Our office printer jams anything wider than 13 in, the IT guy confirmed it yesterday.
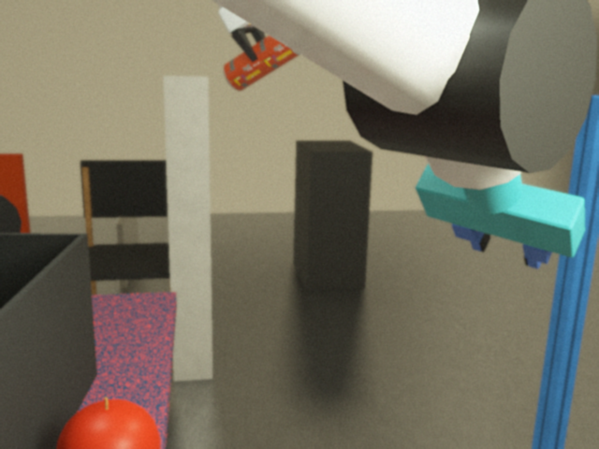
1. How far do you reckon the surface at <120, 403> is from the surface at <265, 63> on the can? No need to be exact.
25 in.
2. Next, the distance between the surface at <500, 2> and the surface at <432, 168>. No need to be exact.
5 in.
